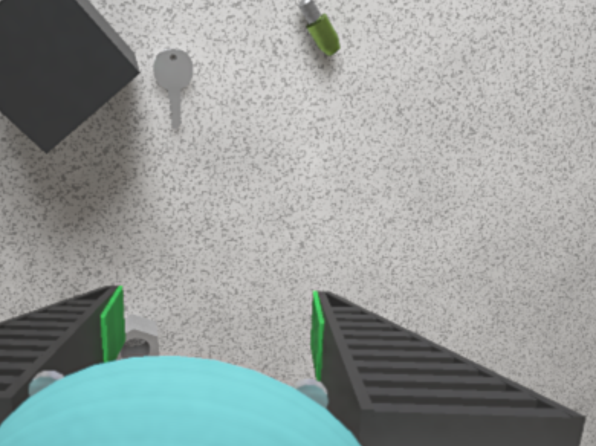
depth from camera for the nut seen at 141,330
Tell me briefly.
I'd estimate 35.1 cm.
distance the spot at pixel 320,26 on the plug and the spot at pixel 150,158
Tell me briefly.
Close to 12.7 cm.
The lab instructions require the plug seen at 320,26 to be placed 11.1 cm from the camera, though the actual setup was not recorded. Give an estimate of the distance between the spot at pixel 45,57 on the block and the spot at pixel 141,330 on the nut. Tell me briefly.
19.6 cm or so.
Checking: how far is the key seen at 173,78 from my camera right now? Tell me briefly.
29.6 cm, roughly.
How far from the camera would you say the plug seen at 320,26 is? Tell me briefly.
Estimated at 30.1 cm.
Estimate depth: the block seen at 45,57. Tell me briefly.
Roughly 22 cm from the viewpoint.
